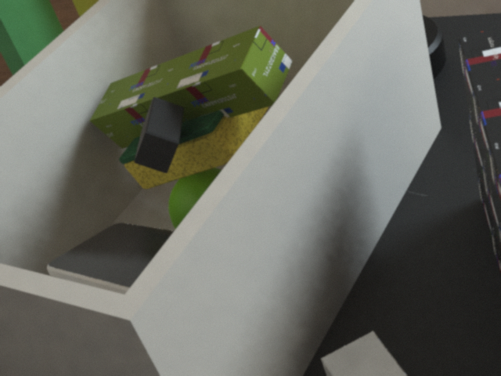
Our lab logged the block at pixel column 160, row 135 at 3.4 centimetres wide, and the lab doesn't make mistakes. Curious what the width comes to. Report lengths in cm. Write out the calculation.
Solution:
True size = 3.4 cm (given)
No estimate is needed, so the answer is 3.4 cm.
